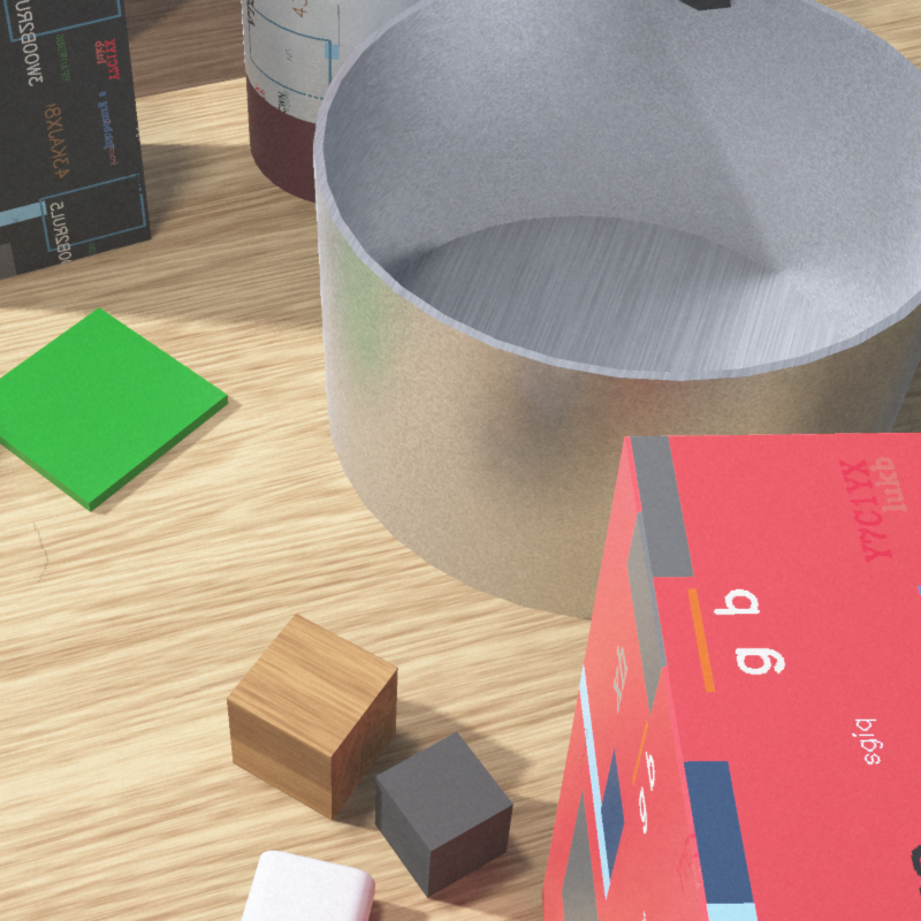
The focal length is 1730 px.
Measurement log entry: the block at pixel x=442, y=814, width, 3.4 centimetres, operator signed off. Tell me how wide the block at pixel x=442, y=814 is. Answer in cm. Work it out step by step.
Real size: about 3.4 cm (as stated)
Answer: 3.4 cm
